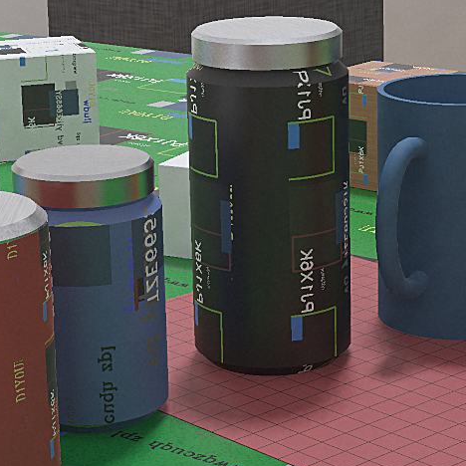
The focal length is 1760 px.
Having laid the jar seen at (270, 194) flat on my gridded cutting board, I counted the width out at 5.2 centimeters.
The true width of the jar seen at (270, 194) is 5.2 centimeters.
